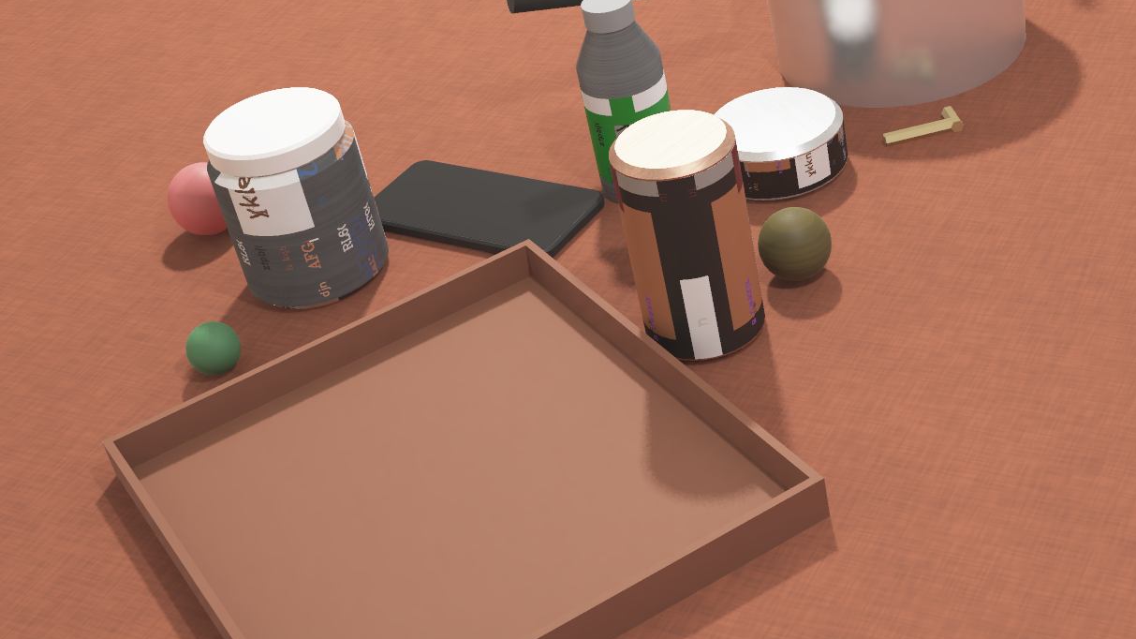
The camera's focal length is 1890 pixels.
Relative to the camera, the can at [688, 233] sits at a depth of 964mm.
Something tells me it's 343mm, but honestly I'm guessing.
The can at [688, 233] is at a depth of 964mm.
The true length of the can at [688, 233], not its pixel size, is 134mm.
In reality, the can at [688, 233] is 64mm wide.
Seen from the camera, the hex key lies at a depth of 1160mm.
